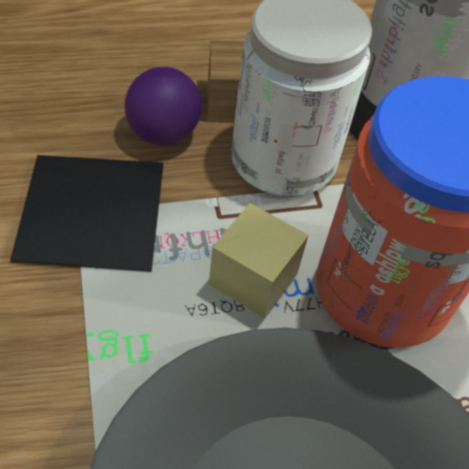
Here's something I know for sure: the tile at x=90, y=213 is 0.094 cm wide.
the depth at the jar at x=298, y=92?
About 0.411 m.
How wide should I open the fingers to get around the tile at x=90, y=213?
Roughly 0.094 m. The 0.094 cm figure must have the wrong number or unit.
